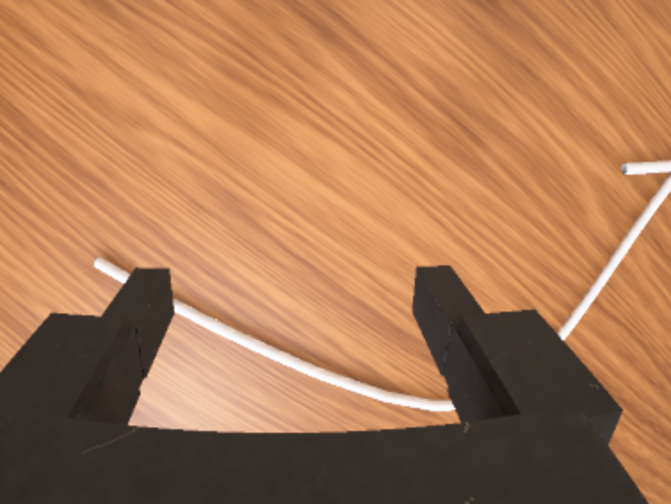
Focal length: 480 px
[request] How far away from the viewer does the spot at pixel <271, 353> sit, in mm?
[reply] 212 millimeters
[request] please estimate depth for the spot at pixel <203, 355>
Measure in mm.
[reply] 217 millimeters
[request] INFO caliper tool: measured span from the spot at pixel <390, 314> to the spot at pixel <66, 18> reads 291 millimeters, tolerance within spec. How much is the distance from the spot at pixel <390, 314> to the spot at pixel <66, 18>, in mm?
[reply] 291 millimeters
